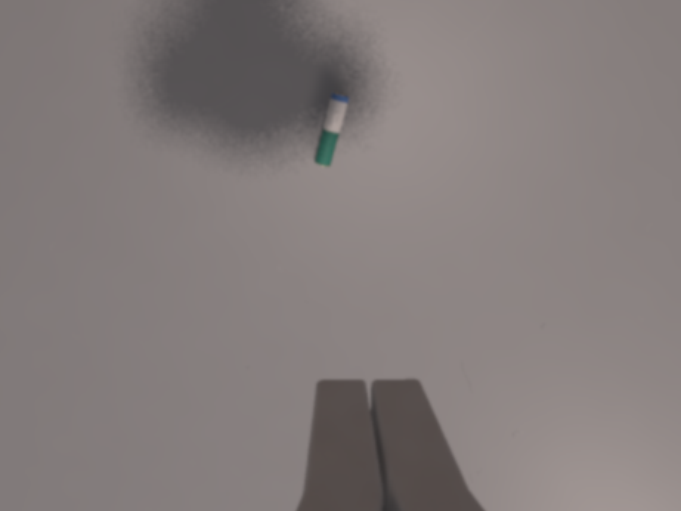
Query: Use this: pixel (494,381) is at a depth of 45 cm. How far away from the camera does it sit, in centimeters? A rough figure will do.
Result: 45 cm
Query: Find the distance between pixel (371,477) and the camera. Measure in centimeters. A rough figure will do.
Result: 9 cm
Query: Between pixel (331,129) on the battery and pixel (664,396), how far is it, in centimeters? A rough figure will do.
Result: 31 cm
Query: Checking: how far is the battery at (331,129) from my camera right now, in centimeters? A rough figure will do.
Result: 37 cm
